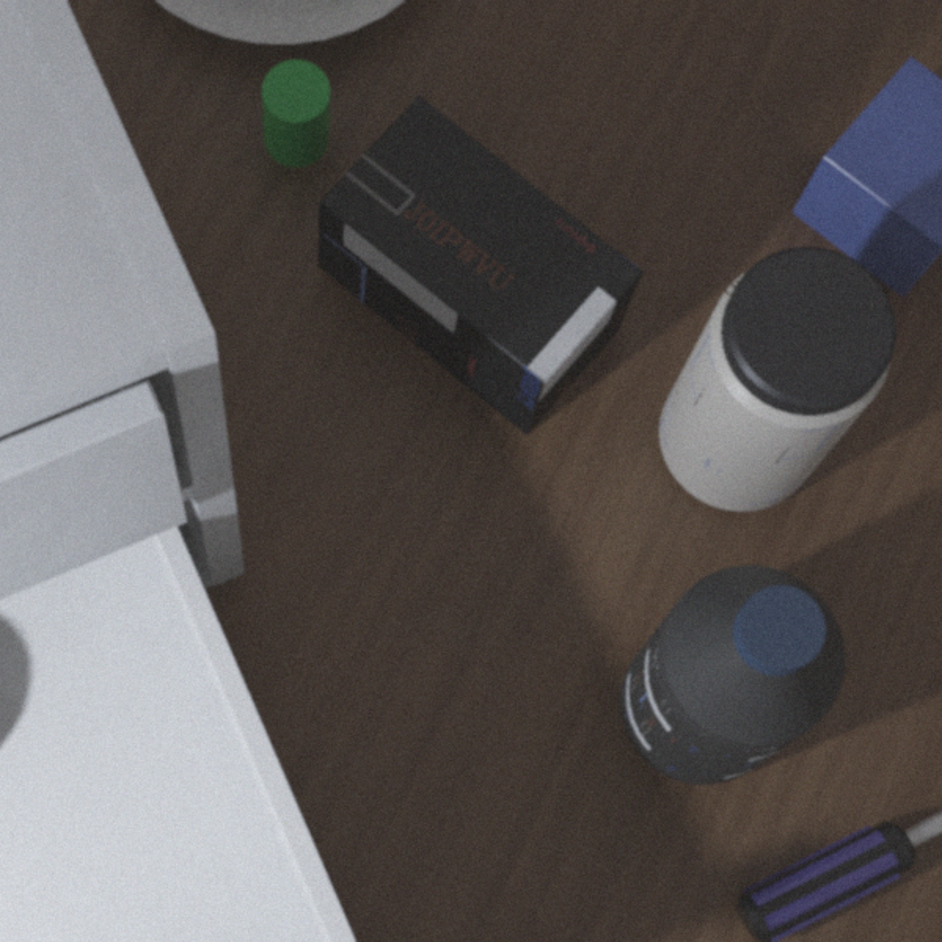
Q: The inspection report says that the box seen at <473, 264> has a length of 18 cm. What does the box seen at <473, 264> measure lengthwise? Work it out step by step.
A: Actual size ≈ 18.0 cm (as stated)
No estimate is needed, so the answer is 18.0 cm.
